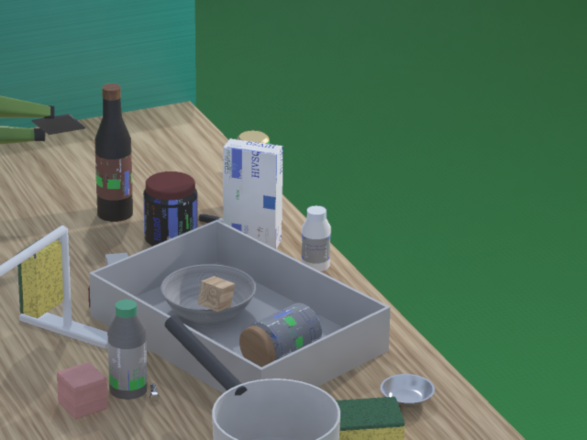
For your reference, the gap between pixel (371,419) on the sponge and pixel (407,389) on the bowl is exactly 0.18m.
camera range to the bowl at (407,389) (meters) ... 3.57
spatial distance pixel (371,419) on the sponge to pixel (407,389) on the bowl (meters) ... 0.18
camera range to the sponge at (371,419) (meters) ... 3.41
